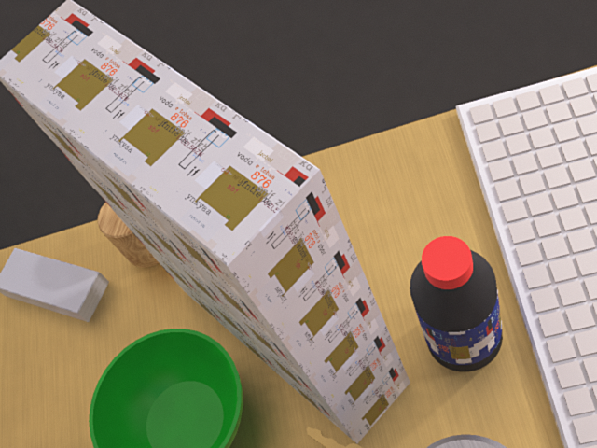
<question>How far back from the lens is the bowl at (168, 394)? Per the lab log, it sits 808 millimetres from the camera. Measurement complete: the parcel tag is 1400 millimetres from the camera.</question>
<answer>808 millimetres</answer>
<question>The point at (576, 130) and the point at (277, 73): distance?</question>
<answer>about 1634 millimetres</answer>
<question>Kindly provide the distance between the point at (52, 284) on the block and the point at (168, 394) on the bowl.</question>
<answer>about 181 millimetres</answer>
